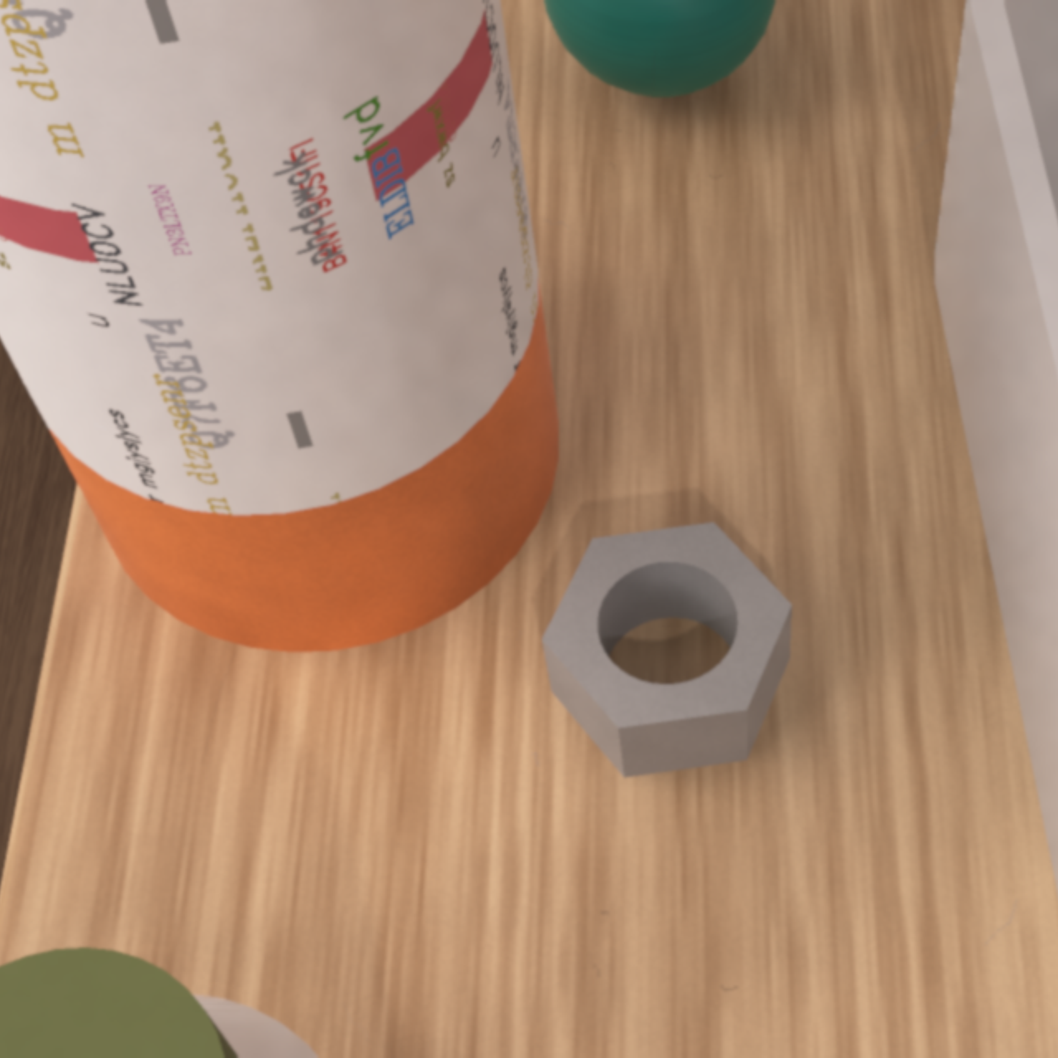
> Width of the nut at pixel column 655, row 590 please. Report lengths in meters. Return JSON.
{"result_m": 0.036}
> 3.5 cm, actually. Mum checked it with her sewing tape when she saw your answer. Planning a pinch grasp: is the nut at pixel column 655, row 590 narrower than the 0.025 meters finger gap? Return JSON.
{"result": false}
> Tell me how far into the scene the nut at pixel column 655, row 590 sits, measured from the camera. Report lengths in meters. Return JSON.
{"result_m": 0.295}
